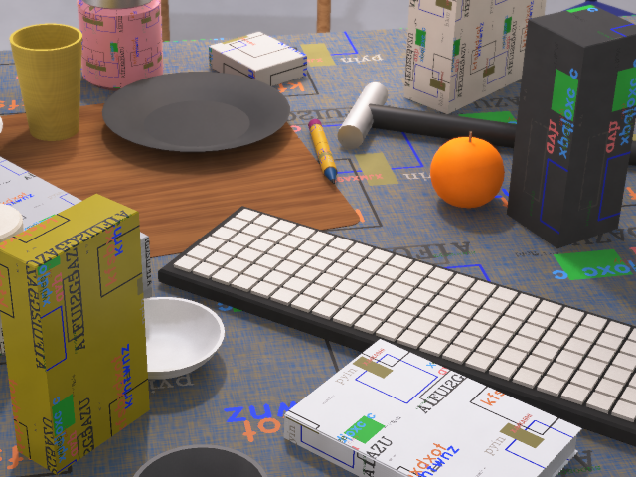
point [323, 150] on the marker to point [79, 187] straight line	239 mm.
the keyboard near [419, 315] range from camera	1031 mm.
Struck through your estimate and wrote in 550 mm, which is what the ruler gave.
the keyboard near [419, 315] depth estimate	550 mm.
